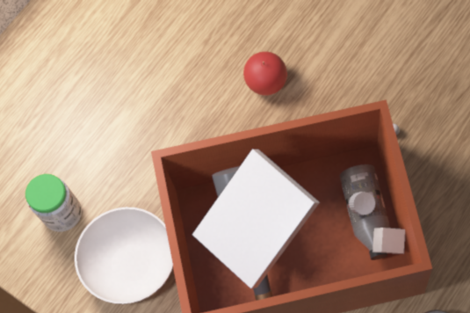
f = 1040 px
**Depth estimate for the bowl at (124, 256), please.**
1.84 metres

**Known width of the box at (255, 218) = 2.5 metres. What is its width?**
It looks closer to 0.14 metres, so I'd double-check that 2.5 metres.

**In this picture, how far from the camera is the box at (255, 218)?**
1.67 metres

